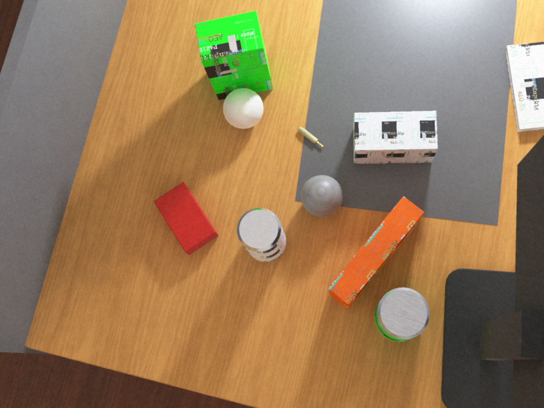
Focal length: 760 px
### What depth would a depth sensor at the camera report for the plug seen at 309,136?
around 1265 mm

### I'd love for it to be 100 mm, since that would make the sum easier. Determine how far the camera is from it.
around 1265 mm

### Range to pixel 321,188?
around 1186 mm

